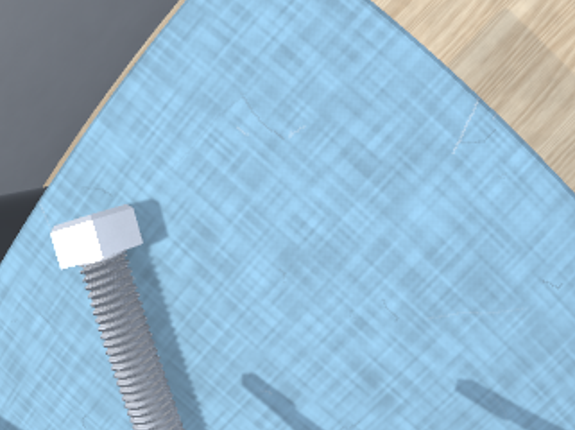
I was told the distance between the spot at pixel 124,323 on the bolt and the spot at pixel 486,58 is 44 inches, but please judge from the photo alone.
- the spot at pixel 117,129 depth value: 8.7 inches
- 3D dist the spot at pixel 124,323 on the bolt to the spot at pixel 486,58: 34.9 inches
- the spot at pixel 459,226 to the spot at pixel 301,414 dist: 3.8 inches
